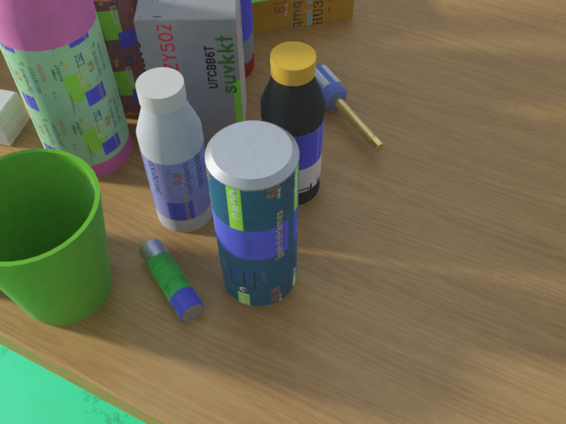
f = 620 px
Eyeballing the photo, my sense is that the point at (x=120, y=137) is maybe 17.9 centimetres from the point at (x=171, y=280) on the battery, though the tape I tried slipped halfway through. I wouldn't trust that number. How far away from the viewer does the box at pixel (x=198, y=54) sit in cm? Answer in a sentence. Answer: The box at pixel (x=198, y=54) is at a depth of 45.3 centimetres.
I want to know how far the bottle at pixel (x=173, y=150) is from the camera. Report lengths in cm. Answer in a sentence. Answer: Seen from the camera, the bottle at pixel (x=173, y=150) lies at a depth of 40.4 centimetres.
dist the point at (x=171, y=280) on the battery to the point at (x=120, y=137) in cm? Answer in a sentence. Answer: As the crow flies, the point at (x=171, y=280) on the battery to the point at (x=120, y=137) is 14.1 centimetres.
